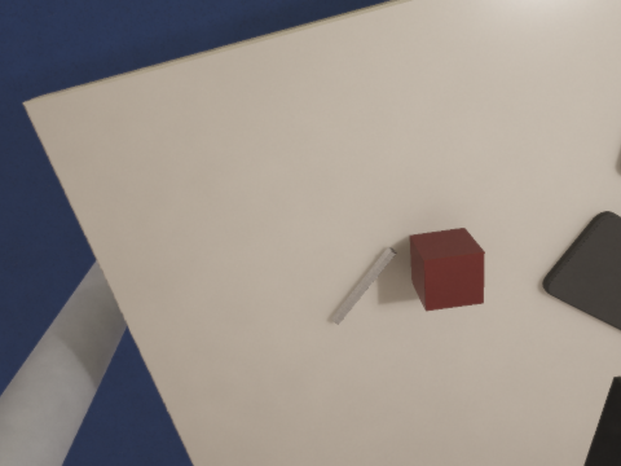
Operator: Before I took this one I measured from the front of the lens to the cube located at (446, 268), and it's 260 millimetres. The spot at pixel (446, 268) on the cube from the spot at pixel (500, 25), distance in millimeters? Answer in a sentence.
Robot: Measured in 3D, the distance from the spot at pixel (446, 268) on the cube to the spot at pixel (500, 25) is 120 millimetres.
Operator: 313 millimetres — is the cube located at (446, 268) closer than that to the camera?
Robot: Yes
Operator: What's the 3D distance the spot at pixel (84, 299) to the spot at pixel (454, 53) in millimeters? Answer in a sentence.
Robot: The spot at pixel (84, 299) and the spot at pixel (454, 53) are 432 millimetres apart.
